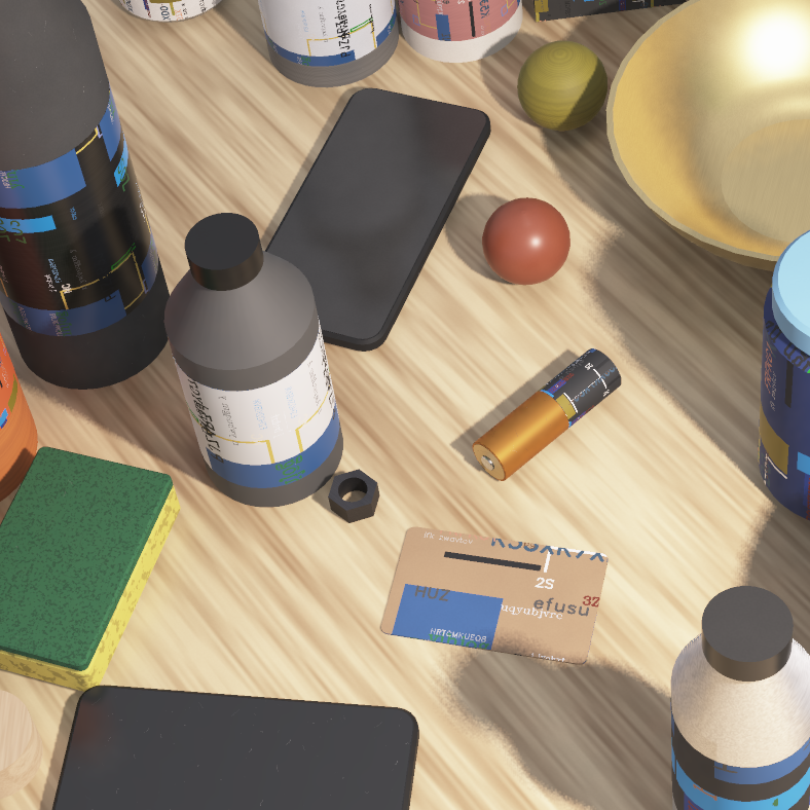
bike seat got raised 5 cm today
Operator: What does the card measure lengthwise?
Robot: Approx. 8.5 cm.
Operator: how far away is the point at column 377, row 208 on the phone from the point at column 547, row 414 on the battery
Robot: Approx. 15.6 cm.
